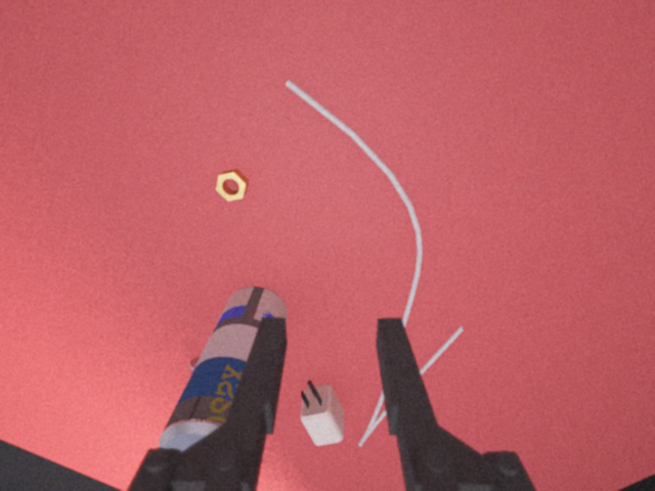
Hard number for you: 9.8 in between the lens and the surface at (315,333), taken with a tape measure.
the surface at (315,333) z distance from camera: 9.8 in
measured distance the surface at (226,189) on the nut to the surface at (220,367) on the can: 3.7 in
